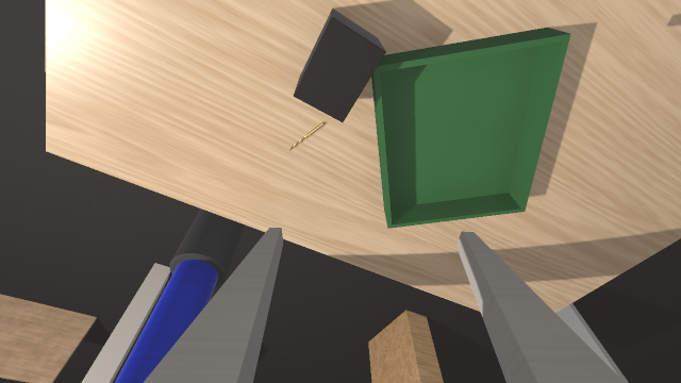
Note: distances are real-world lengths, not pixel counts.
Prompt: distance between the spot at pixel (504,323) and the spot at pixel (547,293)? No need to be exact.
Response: 0.63 meters

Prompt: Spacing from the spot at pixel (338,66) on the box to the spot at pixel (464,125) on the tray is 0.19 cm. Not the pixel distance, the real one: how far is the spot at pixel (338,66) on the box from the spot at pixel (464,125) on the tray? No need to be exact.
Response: About 0.19 meters, going by the photo. Is 0.19 cm a typo?

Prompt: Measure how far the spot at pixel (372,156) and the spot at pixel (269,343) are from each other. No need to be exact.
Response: 2.41 meters

